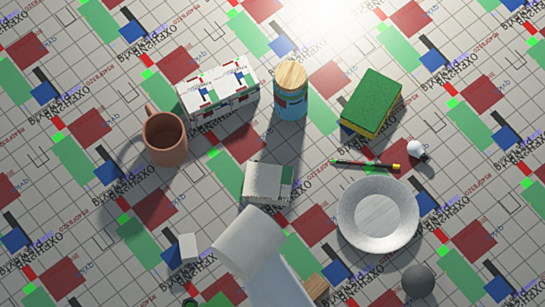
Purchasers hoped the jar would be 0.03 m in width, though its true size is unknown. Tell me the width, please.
about 0.06 m
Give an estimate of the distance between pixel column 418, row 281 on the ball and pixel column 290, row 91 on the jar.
about 0.39 m
